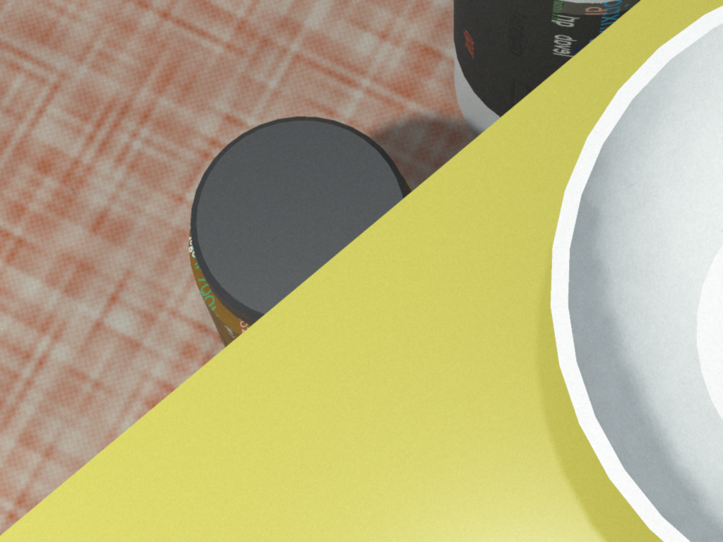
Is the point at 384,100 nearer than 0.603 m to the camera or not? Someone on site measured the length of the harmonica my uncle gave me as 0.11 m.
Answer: no
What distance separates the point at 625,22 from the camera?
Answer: about 0.416 m
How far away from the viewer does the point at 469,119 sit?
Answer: about 0.716 m
